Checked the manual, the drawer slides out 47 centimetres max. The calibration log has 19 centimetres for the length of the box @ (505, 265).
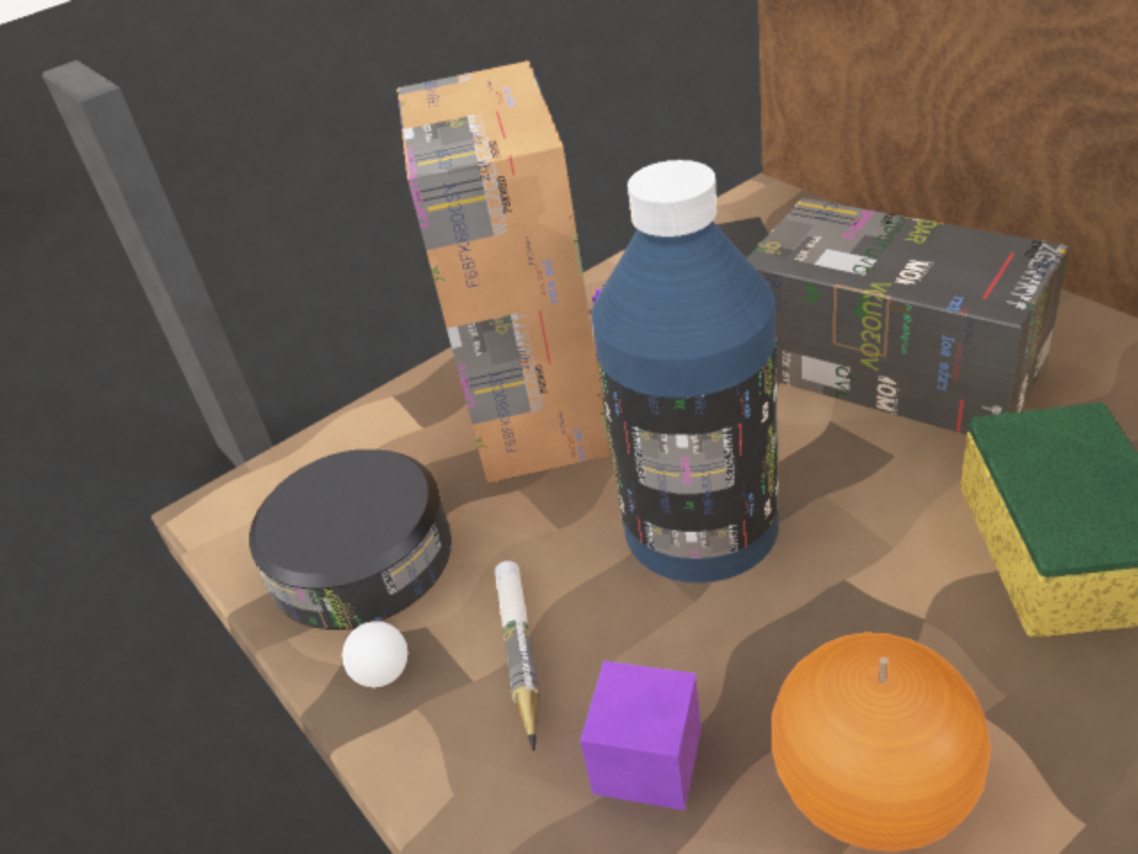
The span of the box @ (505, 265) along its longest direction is 19 centimetres.
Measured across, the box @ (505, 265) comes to 6.1 centimetres.
